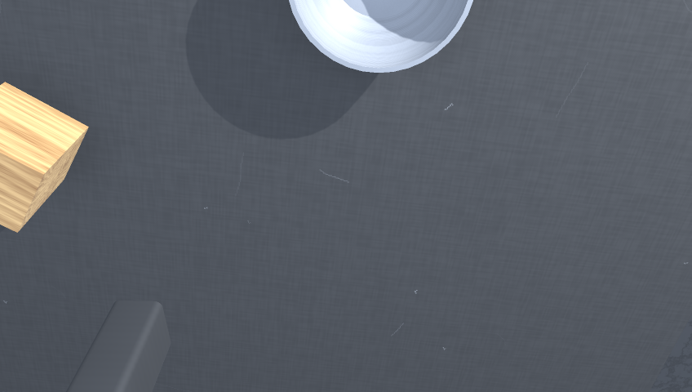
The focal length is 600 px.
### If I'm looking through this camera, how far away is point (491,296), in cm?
49.6 cm

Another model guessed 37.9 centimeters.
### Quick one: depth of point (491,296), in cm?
49.6 cm

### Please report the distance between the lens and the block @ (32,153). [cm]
37.2 cm

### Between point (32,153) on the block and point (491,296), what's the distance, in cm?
35.5 cm

